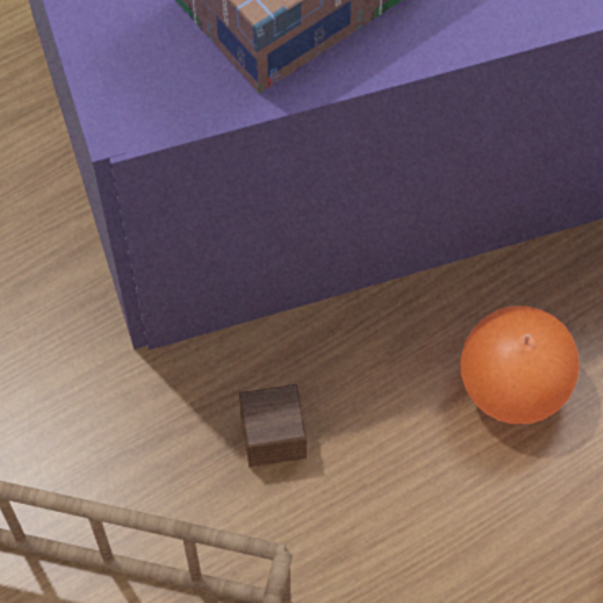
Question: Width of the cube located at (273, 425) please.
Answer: about 36 mm

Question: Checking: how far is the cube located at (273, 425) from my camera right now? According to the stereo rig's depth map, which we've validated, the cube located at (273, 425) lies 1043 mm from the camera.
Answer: 1043 mm

